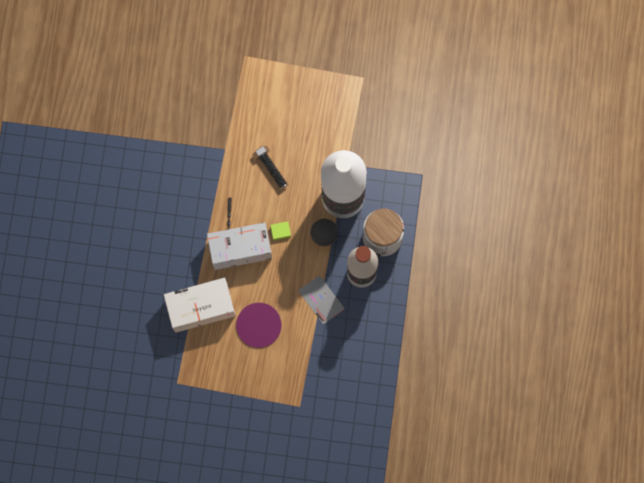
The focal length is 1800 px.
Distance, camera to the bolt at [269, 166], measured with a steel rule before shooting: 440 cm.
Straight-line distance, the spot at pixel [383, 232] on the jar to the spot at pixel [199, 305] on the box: 47 cm.
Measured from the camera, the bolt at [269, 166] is 440 cm away.
